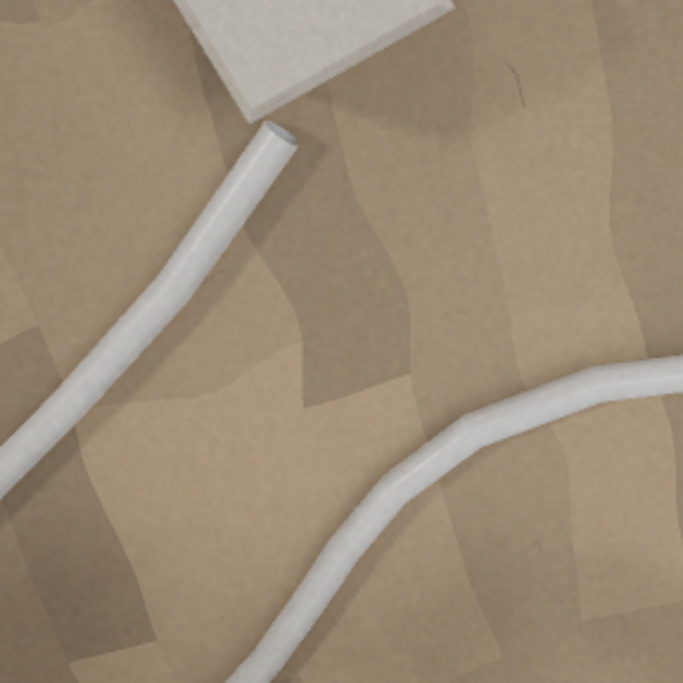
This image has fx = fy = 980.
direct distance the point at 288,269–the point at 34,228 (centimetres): 3.7
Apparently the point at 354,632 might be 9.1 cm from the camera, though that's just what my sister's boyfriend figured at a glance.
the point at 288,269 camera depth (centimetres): 14.7
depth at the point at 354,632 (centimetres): 17.5
